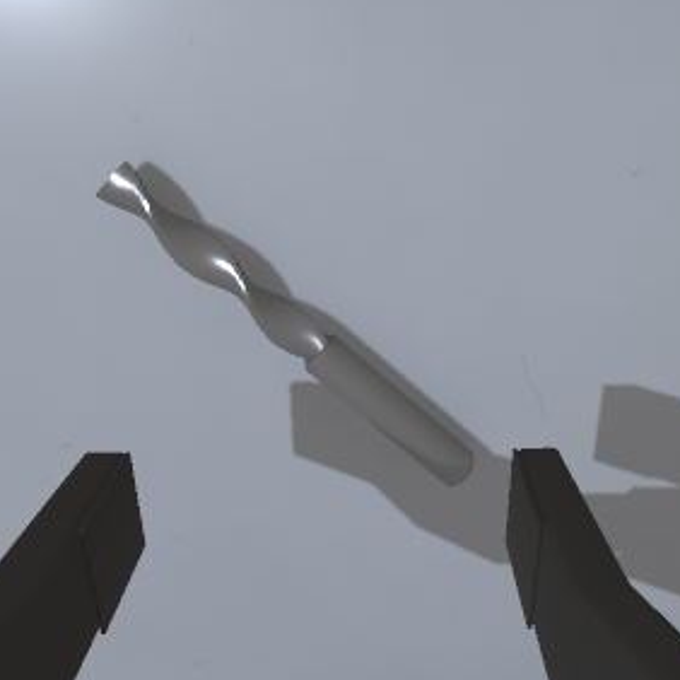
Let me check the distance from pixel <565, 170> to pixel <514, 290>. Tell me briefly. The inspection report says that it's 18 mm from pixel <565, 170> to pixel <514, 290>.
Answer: Straight line: 18 mm.
